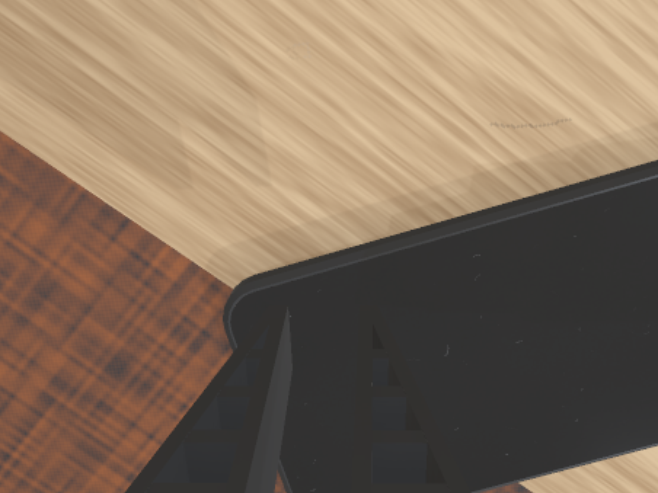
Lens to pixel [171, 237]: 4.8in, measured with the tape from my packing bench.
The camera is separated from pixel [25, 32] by 4.5in.
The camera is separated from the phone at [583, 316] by 4.6in.
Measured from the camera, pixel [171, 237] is 4.8in away.
